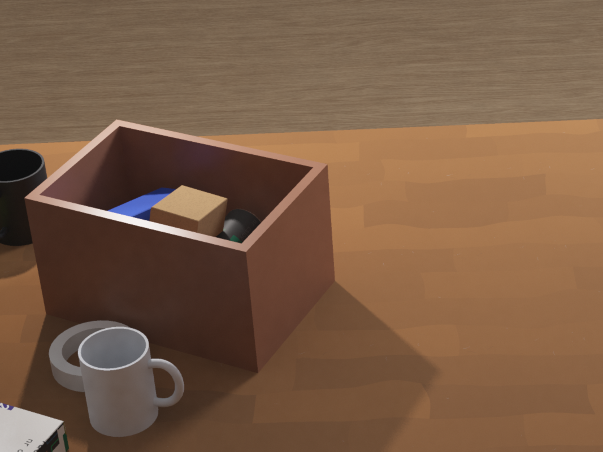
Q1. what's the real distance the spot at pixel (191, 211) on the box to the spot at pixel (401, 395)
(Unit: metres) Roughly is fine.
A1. 0.3 m

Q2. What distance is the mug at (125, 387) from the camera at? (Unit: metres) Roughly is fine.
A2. 1.7 m

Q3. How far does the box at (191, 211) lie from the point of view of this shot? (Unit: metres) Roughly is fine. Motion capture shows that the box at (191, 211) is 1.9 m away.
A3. 1.9 m

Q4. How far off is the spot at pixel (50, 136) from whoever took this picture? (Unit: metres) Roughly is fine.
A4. 4.3 m

